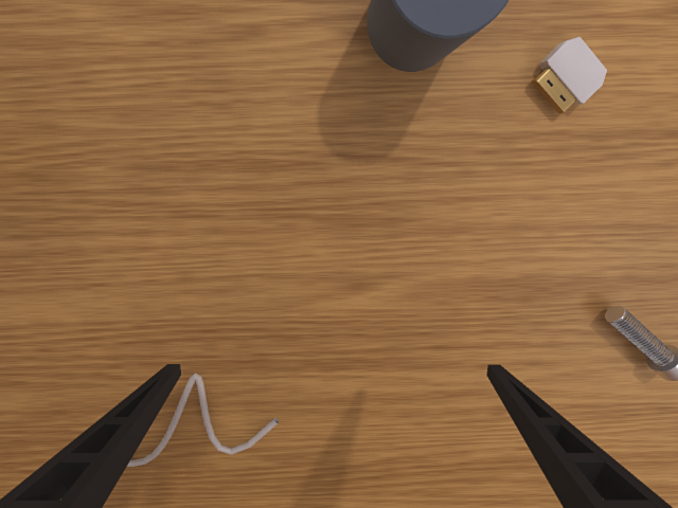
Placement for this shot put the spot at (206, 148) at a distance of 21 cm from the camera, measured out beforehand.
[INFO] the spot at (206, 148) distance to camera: 21 cm
